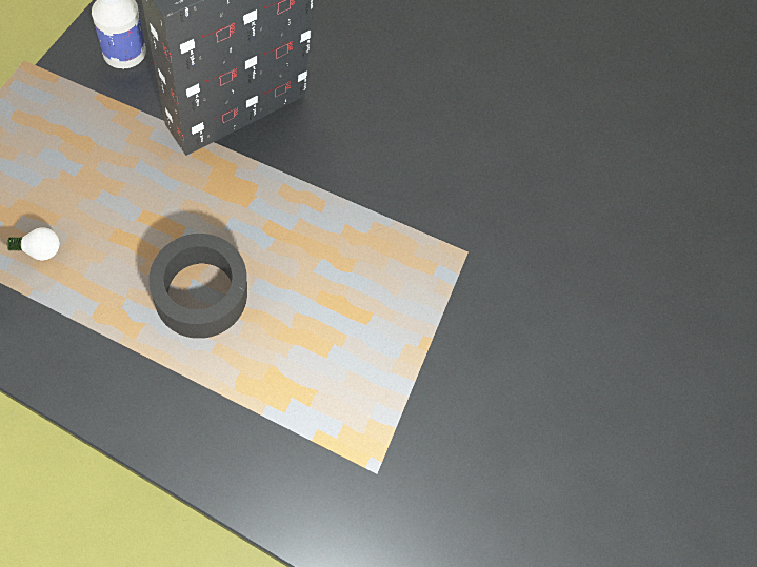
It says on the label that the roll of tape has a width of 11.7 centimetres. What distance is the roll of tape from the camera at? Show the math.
Physical span = 11.7 cm (given)
Edges: (150, 286), (246, 286)
Span in the image = 246 - 150 = 96 px
Focal length: about 780 px
Depth = focal length * physical span / span in the image = 780 * 11.7 / 96 = 95.1 cm
